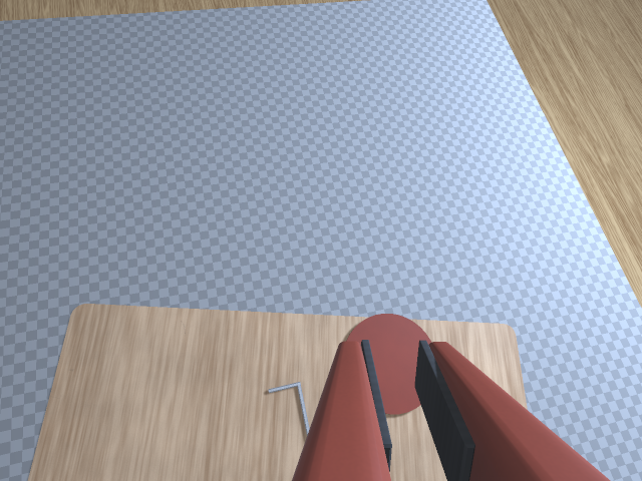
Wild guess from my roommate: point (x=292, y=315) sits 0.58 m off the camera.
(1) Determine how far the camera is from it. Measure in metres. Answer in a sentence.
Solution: The z-distance from the camera to point (x=292, y=315) is 0.398 m.
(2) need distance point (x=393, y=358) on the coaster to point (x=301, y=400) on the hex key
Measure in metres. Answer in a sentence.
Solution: In the real scene, point (x=393, y=358) on the coaster and point (x=301, y=400) on the hex key are separated by 0.096 m, point to point.
